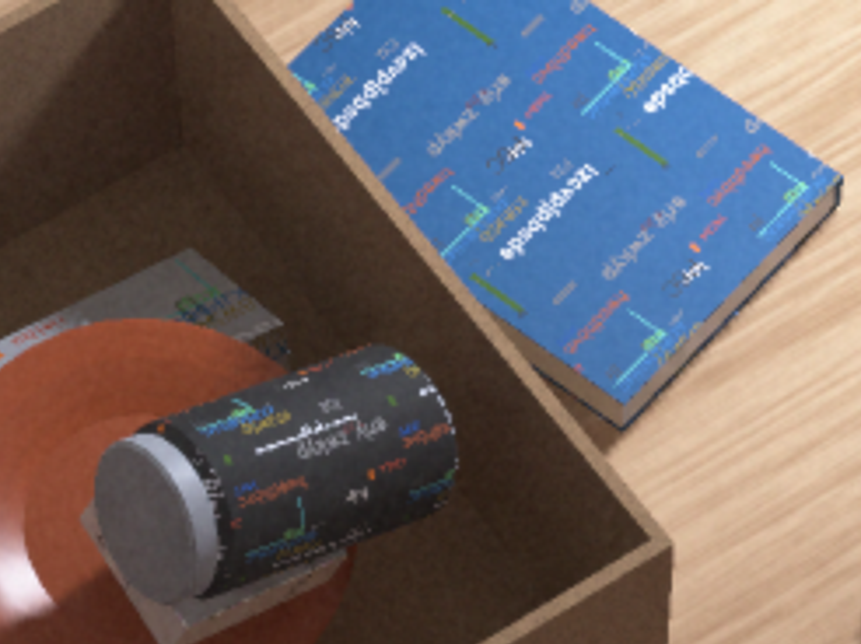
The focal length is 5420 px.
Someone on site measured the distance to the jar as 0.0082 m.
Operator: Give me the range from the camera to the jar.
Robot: That 0.0082 m doesn't fit this picture. I'd estimate 2.35 m.
